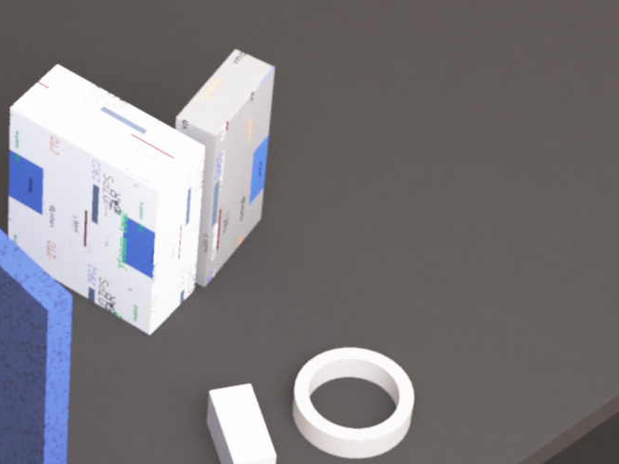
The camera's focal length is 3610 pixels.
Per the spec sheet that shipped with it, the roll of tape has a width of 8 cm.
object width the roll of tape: 8 cm
